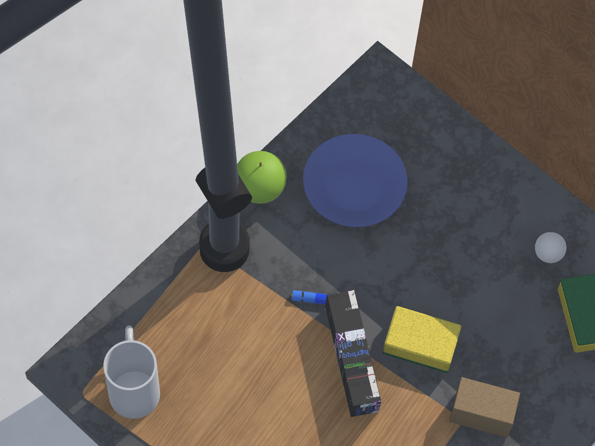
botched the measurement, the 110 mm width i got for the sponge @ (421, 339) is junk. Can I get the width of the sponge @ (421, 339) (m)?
0.09 m

